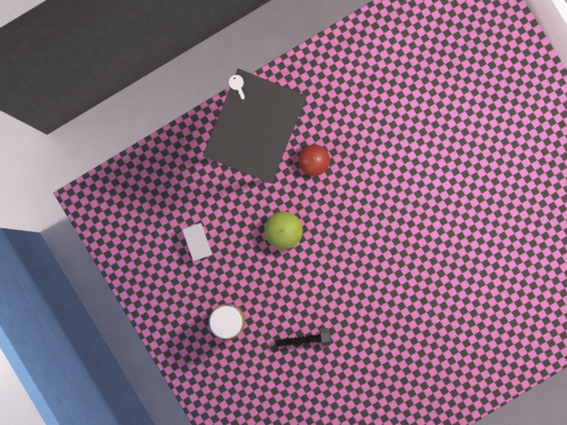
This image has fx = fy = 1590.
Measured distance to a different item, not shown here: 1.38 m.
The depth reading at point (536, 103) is 3.27 m.
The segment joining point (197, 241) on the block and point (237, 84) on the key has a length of 0.39 m.
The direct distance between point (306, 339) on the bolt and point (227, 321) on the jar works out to 0.19 m.
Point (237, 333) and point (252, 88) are 0.49 m apart.
